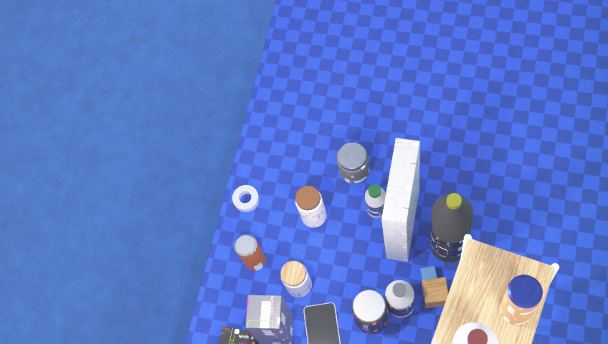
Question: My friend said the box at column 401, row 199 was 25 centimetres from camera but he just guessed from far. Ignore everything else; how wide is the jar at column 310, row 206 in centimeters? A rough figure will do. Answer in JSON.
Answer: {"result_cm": 6}

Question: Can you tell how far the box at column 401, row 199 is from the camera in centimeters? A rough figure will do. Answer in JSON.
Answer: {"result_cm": 176}

